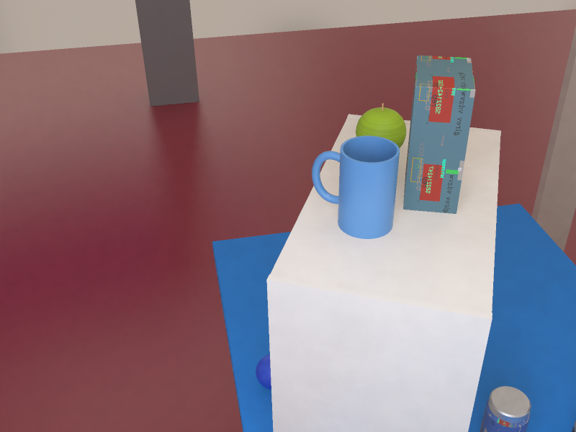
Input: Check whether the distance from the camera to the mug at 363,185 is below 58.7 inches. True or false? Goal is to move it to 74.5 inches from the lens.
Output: True
